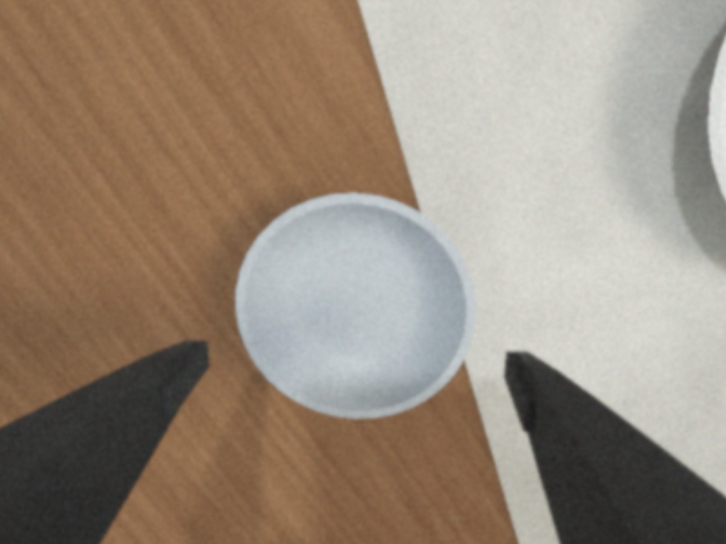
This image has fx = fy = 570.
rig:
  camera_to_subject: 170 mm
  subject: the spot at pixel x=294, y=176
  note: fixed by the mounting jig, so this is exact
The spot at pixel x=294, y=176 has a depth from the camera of 170 mm.
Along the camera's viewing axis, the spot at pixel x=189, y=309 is 186 mm out.
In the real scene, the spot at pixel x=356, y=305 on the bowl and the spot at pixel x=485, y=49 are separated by 82 mm, point to point.
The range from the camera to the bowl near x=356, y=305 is 175 mm.
